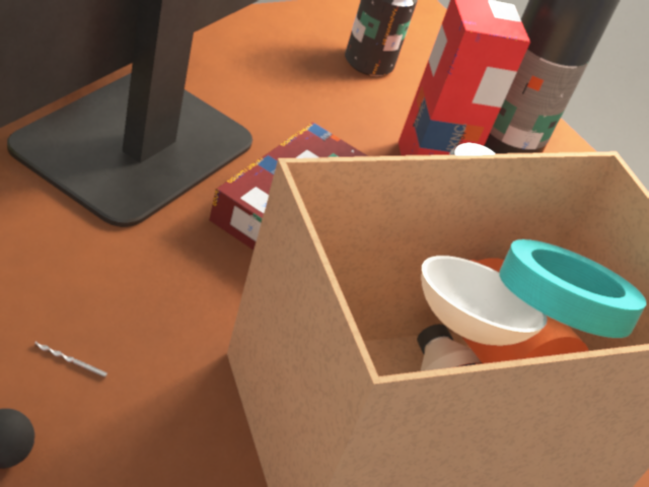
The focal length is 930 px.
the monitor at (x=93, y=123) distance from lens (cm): 97
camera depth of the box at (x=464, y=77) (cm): 95
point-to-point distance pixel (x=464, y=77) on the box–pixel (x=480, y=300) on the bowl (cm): 32
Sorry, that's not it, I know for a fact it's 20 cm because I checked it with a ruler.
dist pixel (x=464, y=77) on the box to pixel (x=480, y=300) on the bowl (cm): 20
